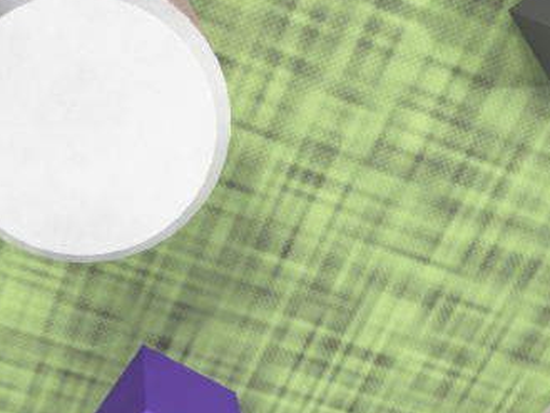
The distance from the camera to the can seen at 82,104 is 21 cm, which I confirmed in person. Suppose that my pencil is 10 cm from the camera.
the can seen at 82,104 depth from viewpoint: 21 cm.
